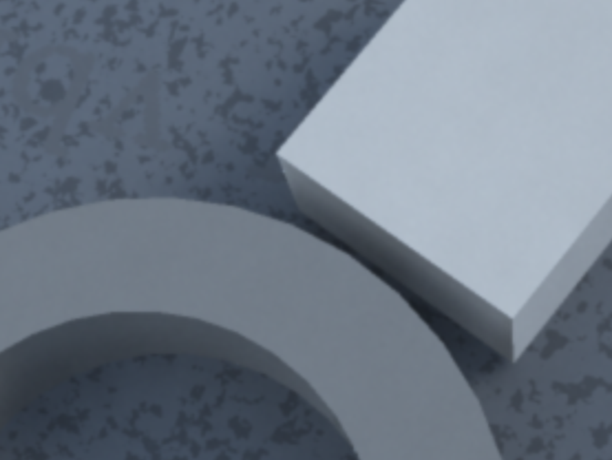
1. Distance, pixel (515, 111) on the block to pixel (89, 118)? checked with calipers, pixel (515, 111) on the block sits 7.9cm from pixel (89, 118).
7.9cm
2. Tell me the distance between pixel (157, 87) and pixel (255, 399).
roughly 6cm
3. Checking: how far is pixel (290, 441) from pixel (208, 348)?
roughly 2cm
